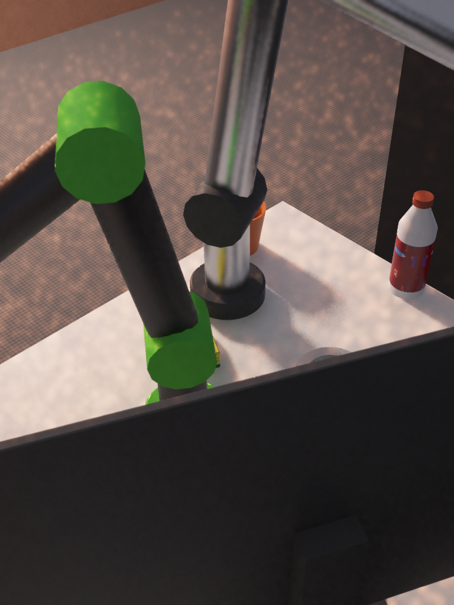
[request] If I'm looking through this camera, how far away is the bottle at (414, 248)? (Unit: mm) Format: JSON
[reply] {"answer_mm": 1174}
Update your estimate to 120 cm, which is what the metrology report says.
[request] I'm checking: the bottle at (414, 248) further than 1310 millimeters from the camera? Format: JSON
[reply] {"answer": false}
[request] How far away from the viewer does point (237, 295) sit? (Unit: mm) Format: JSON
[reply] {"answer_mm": 1233}
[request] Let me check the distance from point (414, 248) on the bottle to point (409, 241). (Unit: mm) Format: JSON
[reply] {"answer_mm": 13}
